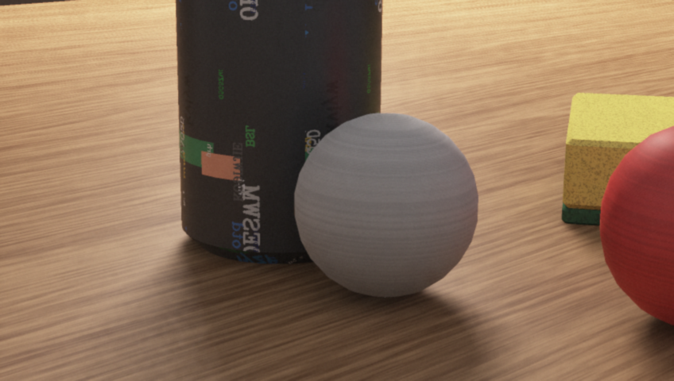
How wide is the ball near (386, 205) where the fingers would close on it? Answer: 2.2 in.
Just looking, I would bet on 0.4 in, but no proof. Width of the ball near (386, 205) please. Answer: 2.2 in.
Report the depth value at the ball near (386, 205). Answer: 13.1 in.
